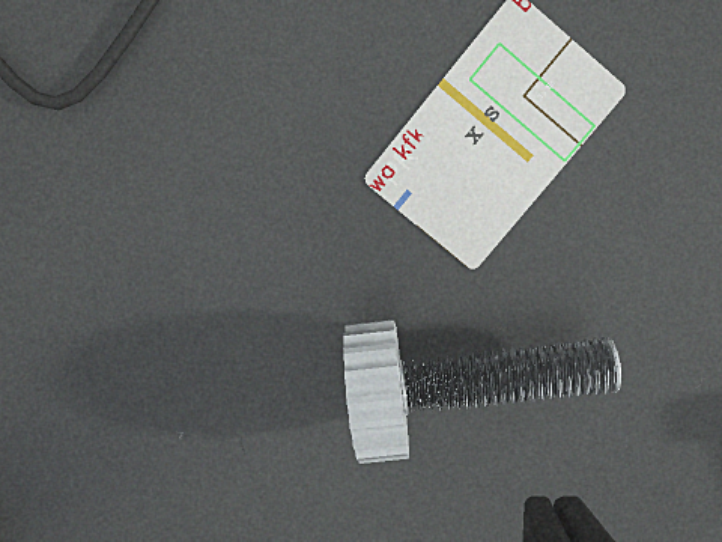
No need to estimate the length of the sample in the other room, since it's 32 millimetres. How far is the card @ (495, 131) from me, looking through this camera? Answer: approx. 248 millimetres
